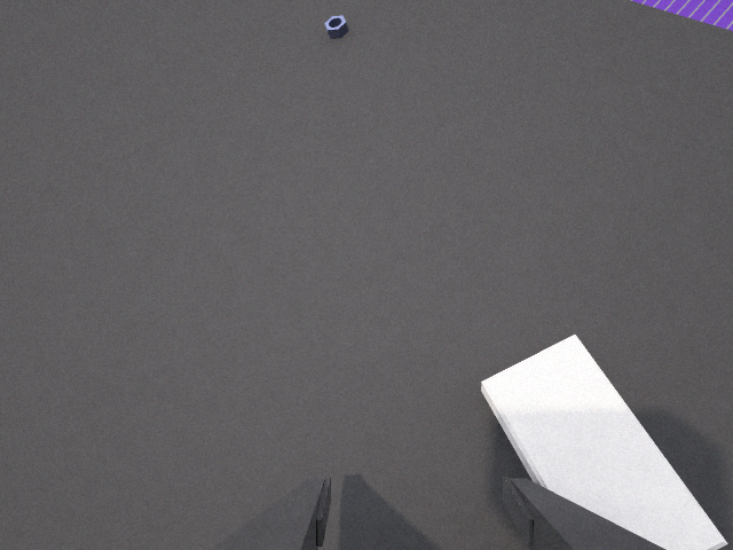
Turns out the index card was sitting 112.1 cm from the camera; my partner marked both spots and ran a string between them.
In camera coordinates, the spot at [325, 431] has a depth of 13.7 cm.
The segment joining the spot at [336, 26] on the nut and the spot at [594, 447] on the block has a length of 21.2 cm.
